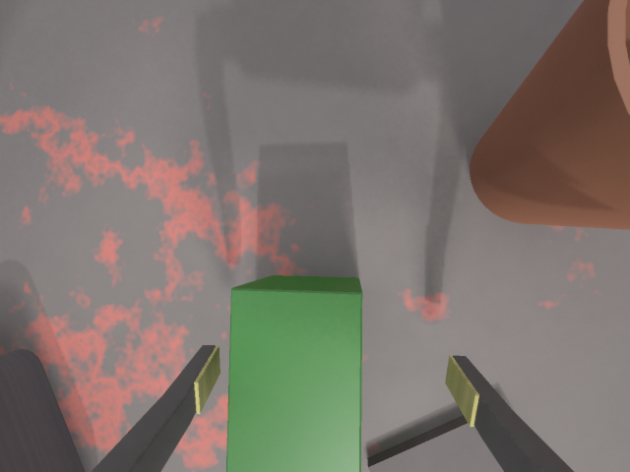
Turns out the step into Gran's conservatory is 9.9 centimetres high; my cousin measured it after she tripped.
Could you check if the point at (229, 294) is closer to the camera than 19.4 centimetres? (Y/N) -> Y.
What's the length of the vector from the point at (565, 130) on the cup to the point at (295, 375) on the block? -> 10.6 centimetres.
